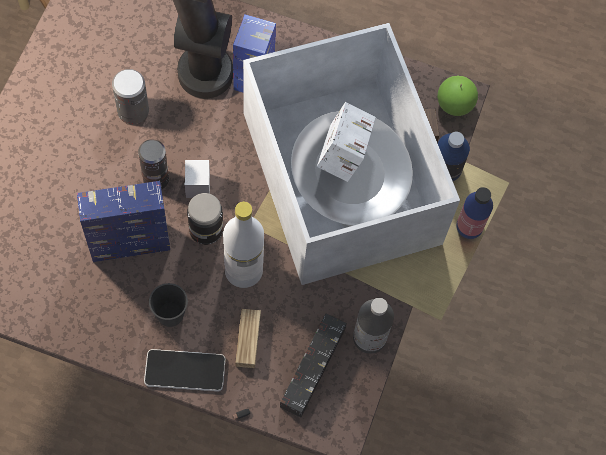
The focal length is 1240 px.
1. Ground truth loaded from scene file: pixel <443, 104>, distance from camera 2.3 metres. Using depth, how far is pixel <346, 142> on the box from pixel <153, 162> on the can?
0.34 metres
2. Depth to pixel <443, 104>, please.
2.3 metres
